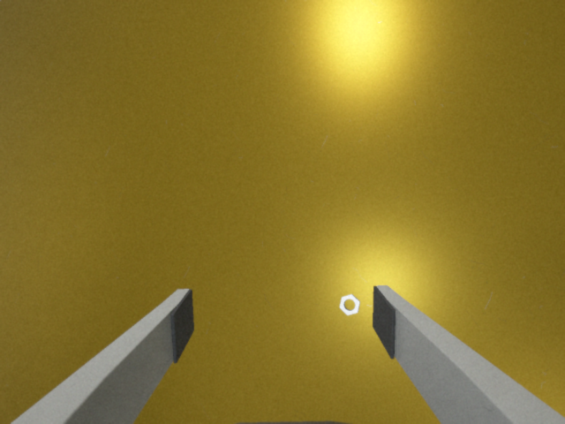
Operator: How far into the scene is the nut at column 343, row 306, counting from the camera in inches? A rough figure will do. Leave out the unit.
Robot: 12
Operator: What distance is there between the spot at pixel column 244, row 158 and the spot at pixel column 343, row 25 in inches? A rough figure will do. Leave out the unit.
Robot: 7
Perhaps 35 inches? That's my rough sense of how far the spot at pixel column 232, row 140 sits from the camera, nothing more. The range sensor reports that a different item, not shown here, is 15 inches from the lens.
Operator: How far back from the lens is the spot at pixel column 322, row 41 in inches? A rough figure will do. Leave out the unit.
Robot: 15
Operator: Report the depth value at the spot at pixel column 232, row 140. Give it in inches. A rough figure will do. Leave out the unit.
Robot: 15
